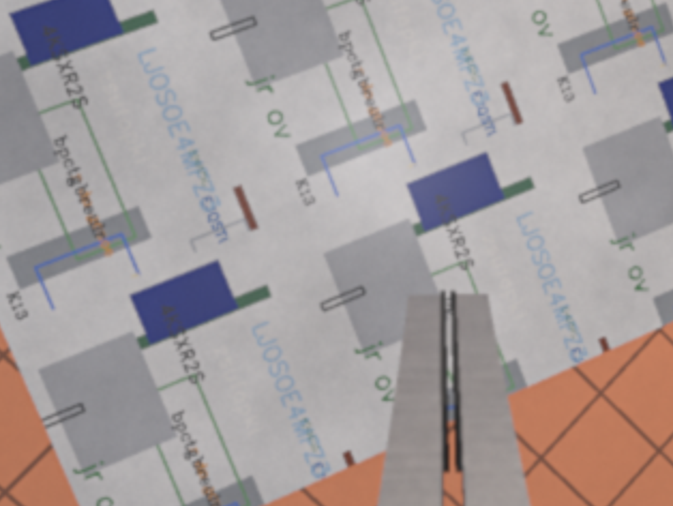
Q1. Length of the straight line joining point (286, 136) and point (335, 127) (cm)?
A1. 1.6 cm.

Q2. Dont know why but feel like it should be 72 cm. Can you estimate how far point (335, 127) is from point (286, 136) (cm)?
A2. 1.6 cm.

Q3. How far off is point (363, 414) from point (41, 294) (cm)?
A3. 10.8 cm.

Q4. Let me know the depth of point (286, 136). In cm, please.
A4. 21.4 cm.

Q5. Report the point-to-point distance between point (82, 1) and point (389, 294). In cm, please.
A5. 13.4 cm.

